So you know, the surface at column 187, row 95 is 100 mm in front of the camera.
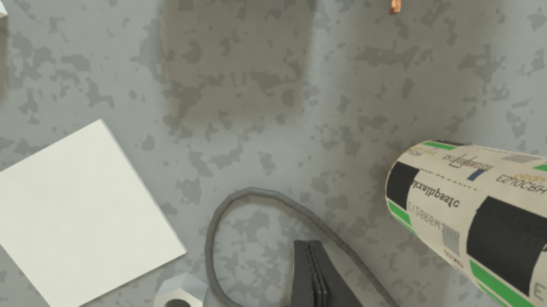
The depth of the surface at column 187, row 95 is 100 mm.
